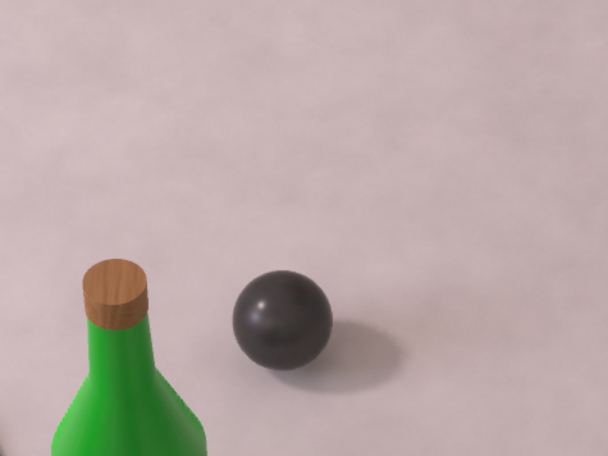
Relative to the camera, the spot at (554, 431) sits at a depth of 2m.
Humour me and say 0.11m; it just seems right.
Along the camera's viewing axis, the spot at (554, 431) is 2m out.
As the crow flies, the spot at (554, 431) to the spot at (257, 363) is 0.17m.
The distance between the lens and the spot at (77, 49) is 2.23m.
